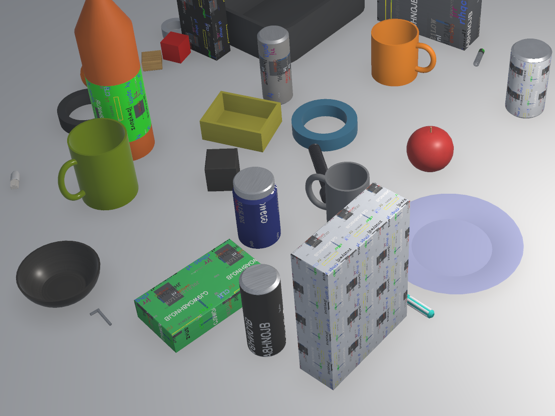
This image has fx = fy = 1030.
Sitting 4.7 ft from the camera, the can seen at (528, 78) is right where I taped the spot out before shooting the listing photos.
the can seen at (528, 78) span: 0.4 ft
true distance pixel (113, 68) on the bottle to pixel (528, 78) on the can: 1.9 ft
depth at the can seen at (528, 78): 4.7 ft
